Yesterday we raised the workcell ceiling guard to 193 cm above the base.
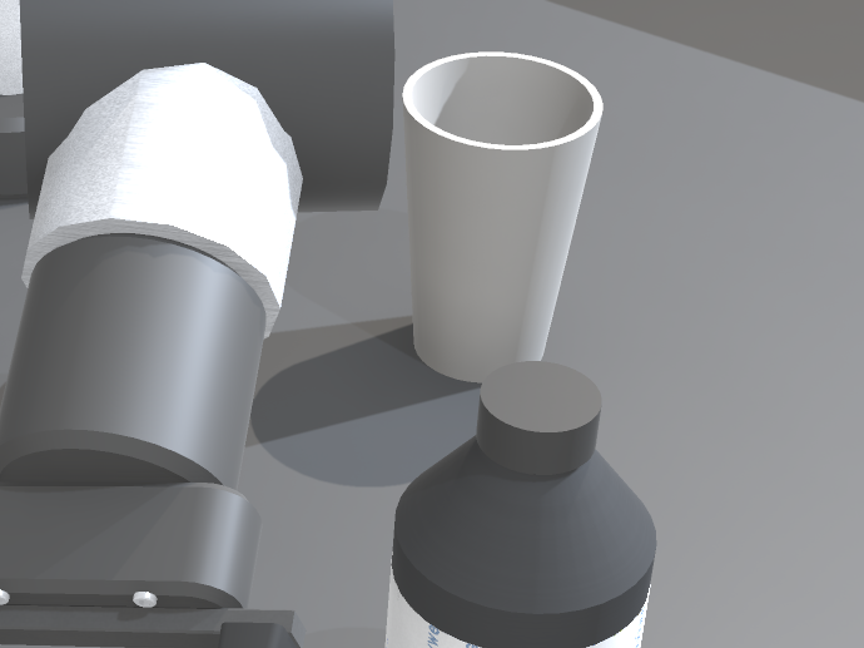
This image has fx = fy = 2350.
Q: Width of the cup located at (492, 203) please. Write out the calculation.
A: Depth ≈ 78.4 cm
Endpoints: (407, 196), (571, 236)
Apparent size = √((571 - 407)² + (236 - 196)²) = 169 px
Real size = depth · apparent size / focal length = 78.4 · 169 / 2350 = 5.6 cm
